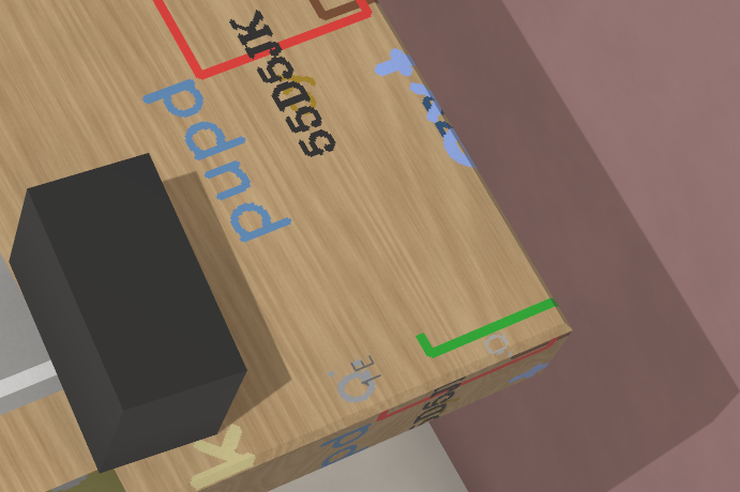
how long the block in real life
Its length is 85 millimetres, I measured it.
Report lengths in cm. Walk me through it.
True span ≈ 8.5 cm (your figure)
Answer: 8.5 cm
